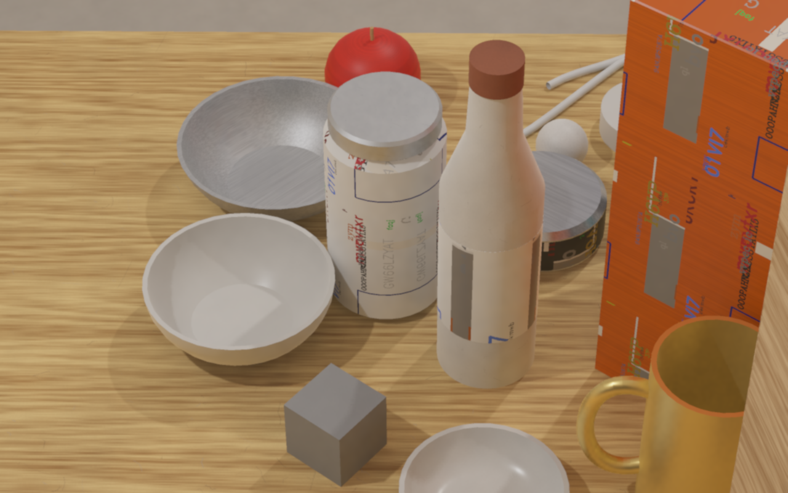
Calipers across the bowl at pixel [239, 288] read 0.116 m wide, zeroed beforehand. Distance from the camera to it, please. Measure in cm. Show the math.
Real size ≈ 11.6 cm, as given
Edges: (142, 289), (333, 289)
Apparent size = 333 − 142 = 191 px
Focal length ≈ 2000 px
Depth = focal length × real size / apparent size = 2000 × 11.6 / 191 = 121.5 cm
